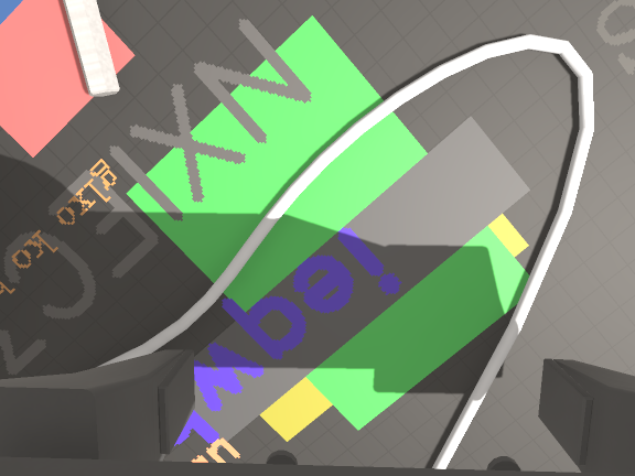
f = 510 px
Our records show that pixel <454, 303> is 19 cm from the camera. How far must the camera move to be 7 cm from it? 12 cm
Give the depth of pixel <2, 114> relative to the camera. around 17.8 cm
